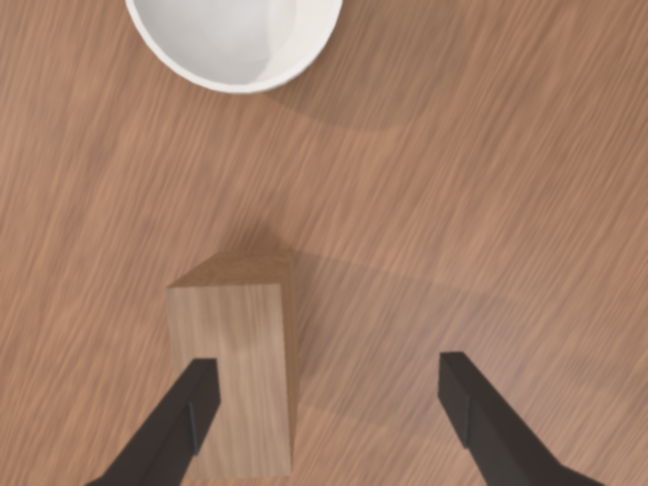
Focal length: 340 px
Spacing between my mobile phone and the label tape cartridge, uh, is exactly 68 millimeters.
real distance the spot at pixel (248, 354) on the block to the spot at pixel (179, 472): 54 millimeters
